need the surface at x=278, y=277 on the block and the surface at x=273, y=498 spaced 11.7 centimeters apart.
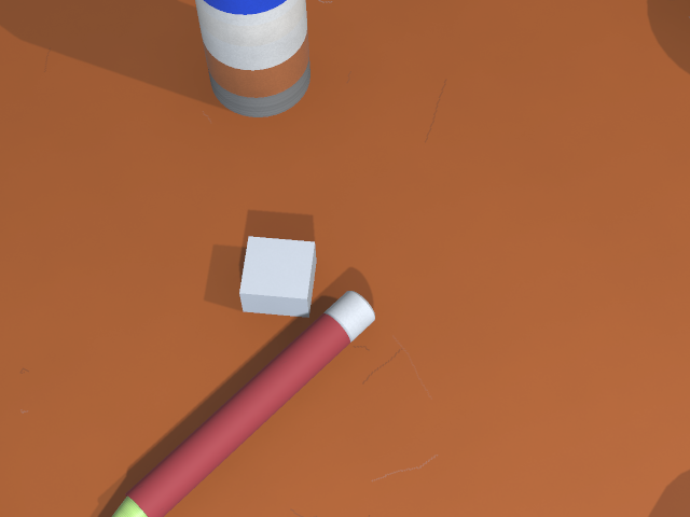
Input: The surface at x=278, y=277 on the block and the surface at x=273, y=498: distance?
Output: 8.6 centimeters.
